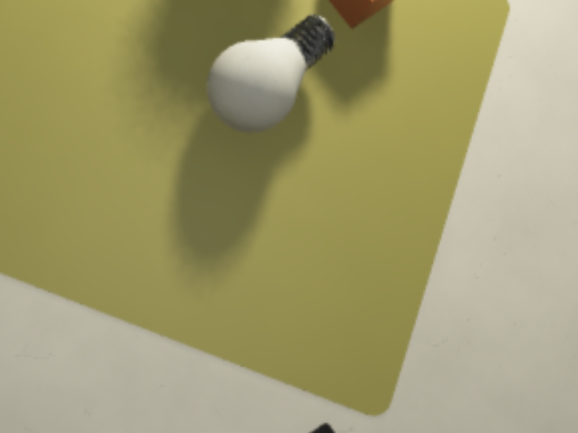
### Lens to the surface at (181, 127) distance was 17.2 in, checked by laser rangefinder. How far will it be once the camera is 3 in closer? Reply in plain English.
Going by the figure you gave, it's 14.2 in.

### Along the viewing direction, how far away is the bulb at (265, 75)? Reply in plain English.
It's 15.8 in away.

